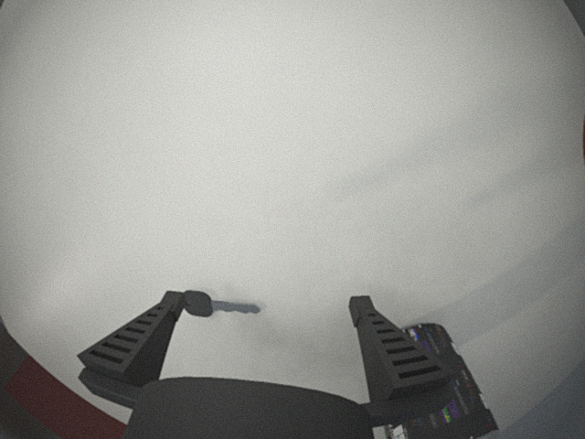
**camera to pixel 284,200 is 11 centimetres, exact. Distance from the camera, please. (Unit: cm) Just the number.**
11

